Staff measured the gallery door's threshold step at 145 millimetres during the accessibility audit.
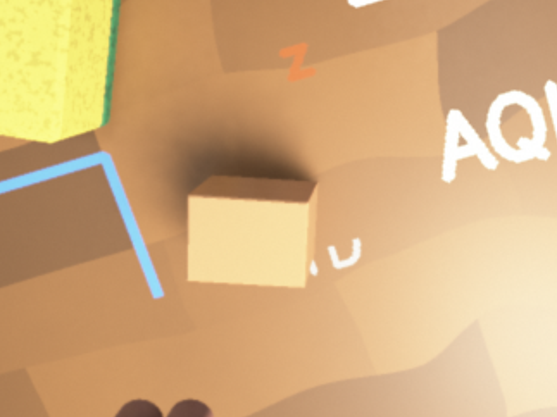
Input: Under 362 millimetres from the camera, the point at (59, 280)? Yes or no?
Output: Yes
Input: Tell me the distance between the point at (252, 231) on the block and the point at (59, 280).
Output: ~92 millimetres
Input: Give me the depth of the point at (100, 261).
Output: Roughly 260 millimetres from the viewpoint.
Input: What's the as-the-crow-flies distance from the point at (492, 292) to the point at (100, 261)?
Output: About 151 millimetres.
